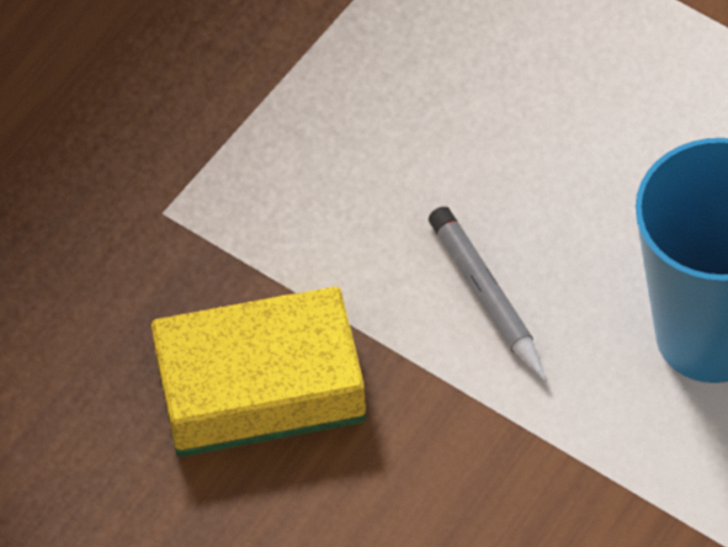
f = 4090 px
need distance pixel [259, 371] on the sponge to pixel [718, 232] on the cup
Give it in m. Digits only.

0.24

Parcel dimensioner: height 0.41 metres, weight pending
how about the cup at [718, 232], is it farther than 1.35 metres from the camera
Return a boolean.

True

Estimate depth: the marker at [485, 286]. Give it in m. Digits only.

2.09

